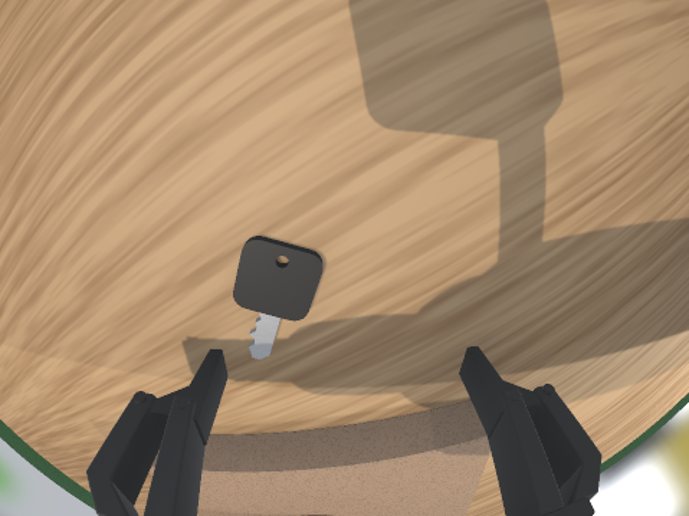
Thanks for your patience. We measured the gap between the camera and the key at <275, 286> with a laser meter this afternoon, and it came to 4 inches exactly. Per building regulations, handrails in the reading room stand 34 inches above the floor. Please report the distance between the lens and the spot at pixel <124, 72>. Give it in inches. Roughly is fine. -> 3 inches
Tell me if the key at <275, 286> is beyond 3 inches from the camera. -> yes
